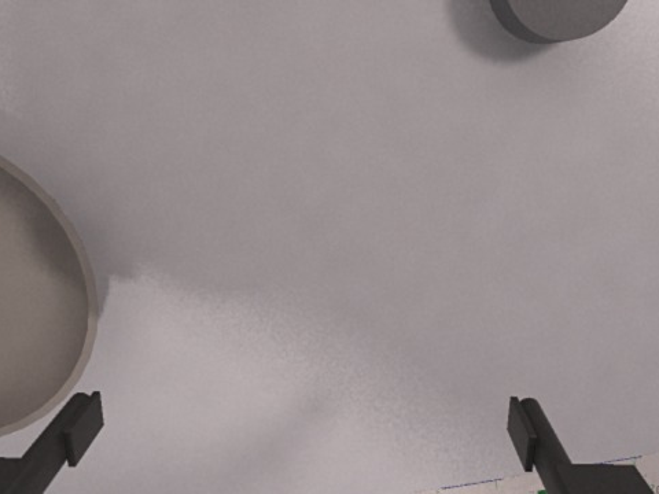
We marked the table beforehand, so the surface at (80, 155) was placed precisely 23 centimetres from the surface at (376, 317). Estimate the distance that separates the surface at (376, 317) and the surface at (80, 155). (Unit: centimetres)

23

